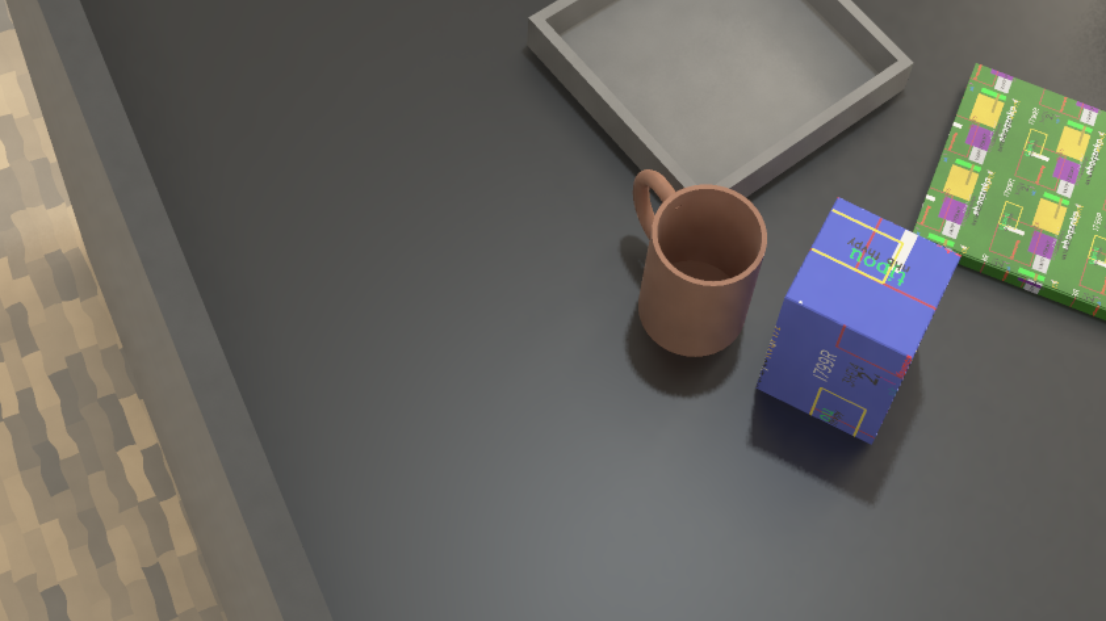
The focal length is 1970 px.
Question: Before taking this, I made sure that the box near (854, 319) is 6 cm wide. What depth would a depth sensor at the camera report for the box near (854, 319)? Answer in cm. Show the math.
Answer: True size ≈ 6.0 cm (given)
Edge pixels: (789, 289), (916, 350)
Size in pixels = √((916 − 789)² + (350 − 289)²) = 141 px
Depth = focal length × true size ÷ size in pixels = 1970 × 6.0 ÷ 141 = 83.8 cm
